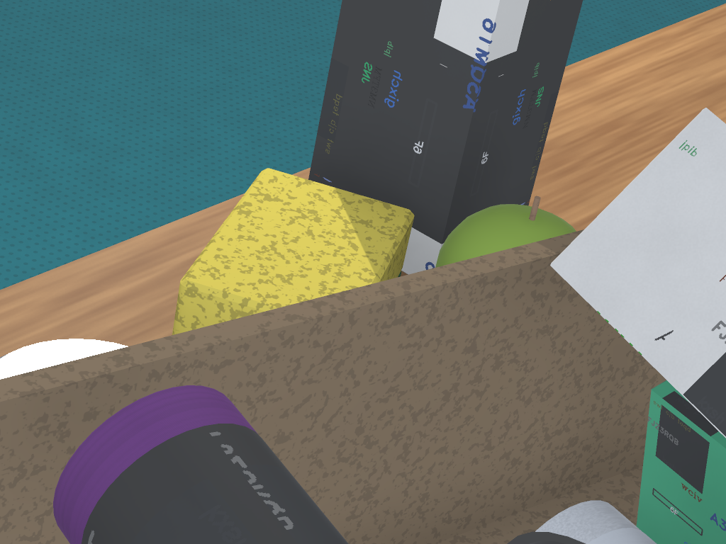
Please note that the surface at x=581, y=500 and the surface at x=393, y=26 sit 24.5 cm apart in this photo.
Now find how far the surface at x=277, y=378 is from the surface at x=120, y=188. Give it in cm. As the crow flies, the surface at x=120, y=188 to the surface at x=277, y=378 is 214.6 cm.
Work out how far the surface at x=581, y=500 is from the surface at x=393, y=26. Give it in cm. Taking depth into account, the surface at x=581, y=500 and the surface at x=393, y=26 are 24.5 cm apart.
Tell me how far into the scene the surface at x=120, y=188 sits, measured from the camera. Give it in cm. Along the camera's viewing axis, the surface at x=120, y=188 is 270.3 cm out.
